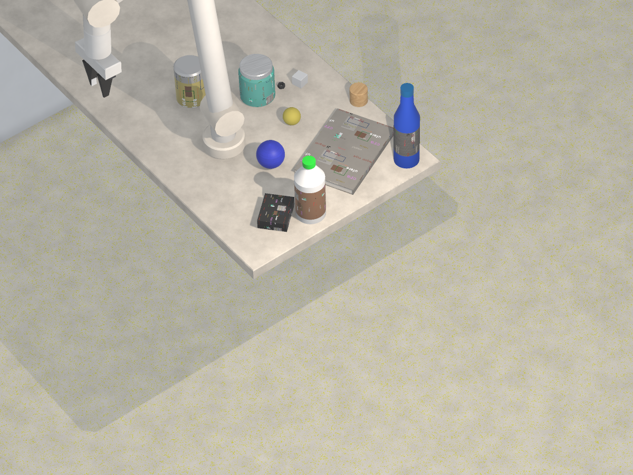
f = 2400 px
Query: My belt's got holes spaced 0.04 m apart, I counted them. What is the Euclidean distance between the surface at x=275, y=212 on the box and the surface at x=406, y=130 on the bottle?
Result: 0.35 m.
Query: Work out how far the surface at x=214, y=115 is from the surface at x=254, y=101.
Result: 0.2 m.
